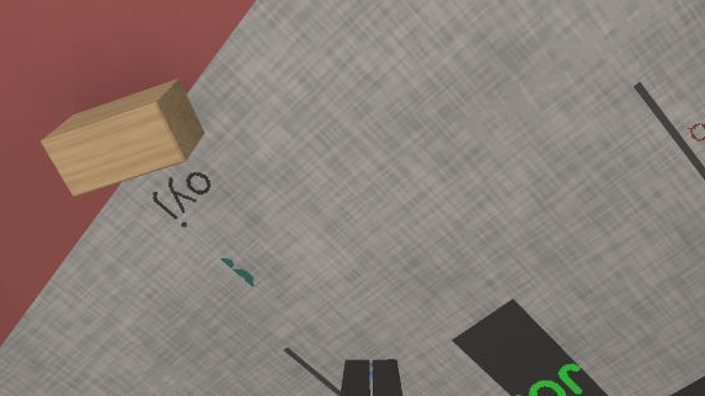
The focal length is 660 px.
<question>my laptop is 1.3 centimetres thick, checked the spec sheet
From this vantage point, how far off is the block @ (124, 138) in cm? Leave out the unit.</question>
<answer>27.8</answer>
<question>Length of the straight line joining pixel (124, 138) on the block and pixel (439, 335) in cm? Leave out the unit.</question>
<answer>19.6</answer>
